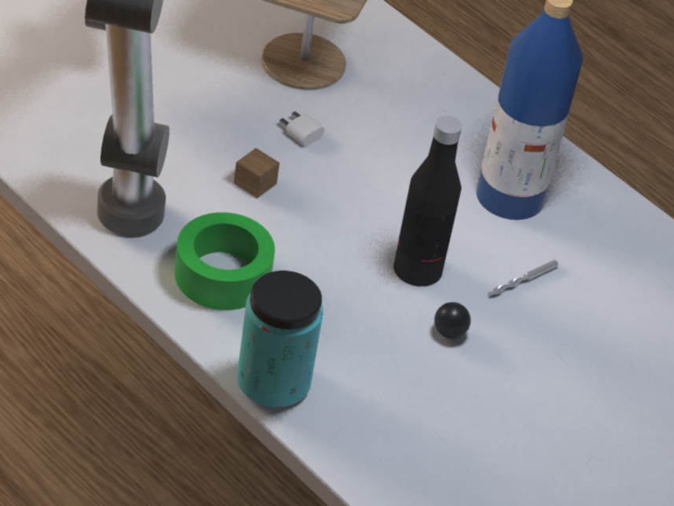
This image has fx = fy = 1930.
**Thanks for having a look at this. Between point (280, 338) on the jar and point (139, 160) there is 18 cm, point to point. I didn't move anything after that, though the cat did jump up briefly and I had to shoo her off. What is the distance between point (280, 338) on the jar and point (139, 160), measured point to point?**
18 cm.

